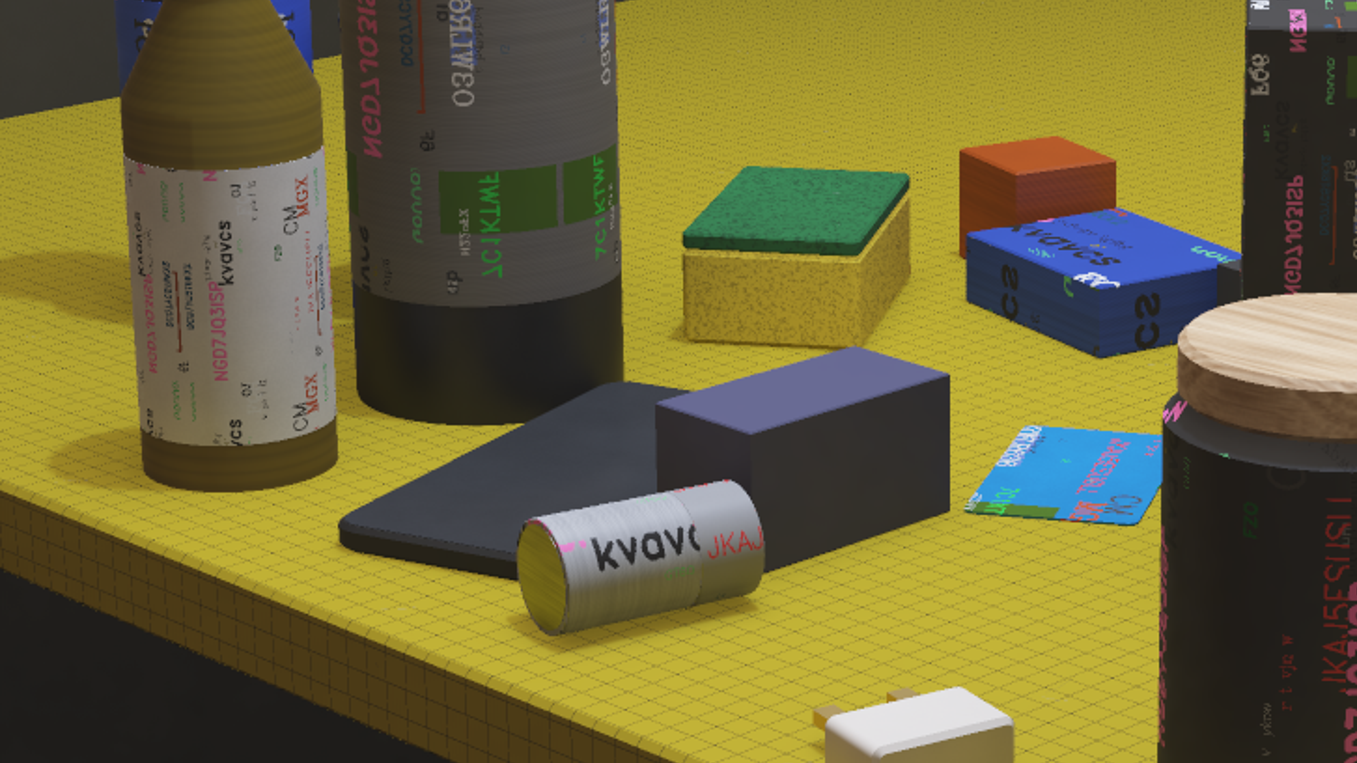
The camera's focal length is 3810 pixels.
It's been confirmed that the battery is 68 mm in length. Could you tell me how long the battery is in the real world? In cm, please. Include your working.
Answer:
Physical span = 6.8 cm, as given
No estimate is needed, so the answer is 6.8 cm.
